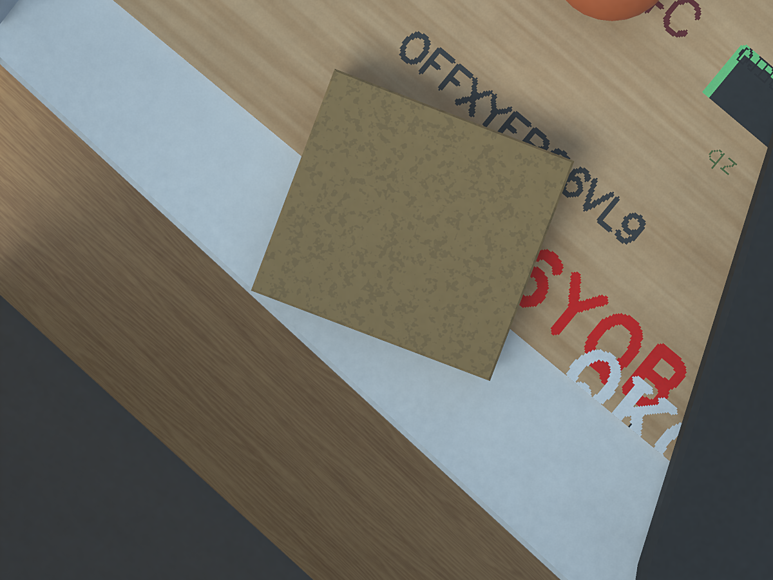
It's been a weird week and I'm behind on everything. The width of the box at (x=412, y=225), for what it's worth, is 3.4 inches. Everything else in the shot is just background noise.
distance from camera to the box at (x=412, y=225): 16.2 inches.
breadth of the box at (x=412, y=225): 3.4 inches.
